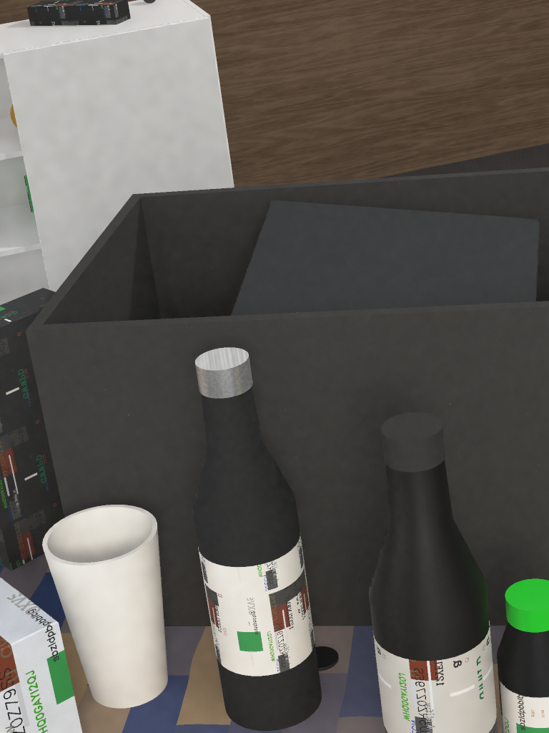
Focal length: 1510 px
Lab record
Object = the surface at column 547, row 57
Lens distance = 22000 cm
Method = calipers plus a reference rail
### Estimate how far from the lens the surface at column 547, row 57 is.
22000 cm can't be right. It looks like about 459.7 cm.

